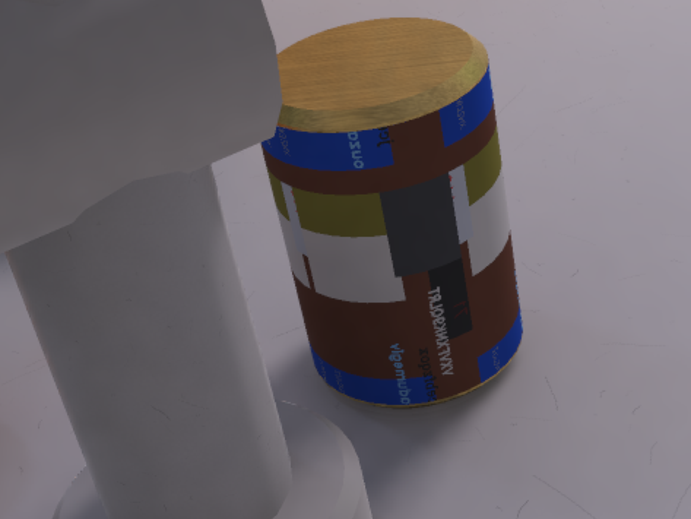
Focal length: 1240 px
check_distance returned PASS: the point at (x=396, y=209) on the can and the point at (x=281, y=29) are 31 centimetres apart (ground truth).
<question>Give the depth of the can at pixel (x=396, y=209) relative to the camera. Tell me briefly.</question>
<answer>The can at pixel (x=396, y=209) sits 30.2 centimetres from the camera.</answer>
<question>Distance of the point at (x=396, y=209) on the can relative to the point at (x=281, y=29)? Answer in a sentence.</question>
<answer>The direct distance between the point at (x=396, y=209) on the can and the point at (x=281, y=29) works out to 31 centimetres.</answer>
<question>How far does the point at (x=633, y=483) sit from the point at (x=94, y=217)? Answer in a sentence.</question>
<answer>The Euclidean distance from the point at (x=94, y=217) to the point at (x=633, y=483) measures 15.2 centimetres.</answer>
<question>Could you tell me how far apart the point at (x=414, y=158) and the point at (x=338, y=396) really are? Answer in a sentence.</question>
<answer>Measured point to point, the point at (x=414, y=158) and the point at (x=338, y=396) are 8.4 centimetres apart.</answer>
